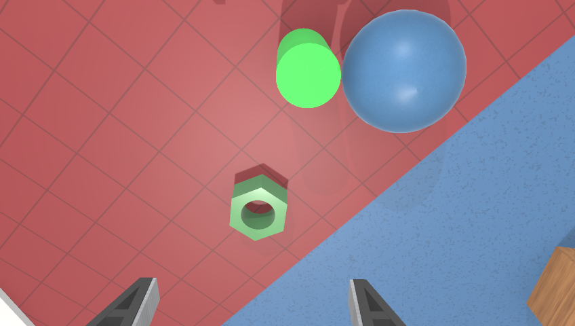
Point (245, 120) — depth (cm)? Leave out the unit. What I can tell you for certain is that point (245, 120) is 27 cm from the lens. 27
